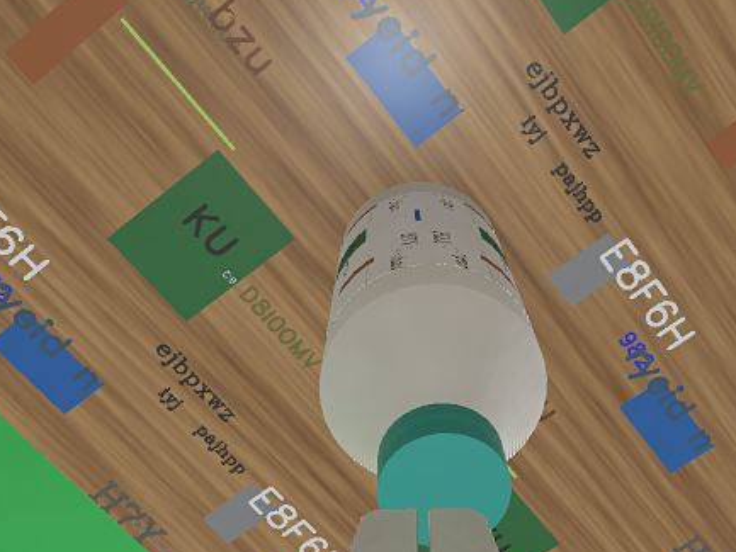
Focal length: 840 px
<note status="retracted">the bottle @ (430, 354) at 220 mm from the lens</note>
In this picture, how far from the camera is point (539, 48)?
301 mm.
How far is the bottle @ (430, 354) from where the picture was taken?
Its depth is about 207 mm.
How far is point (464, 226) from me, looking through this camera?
I'd say 275 mm.
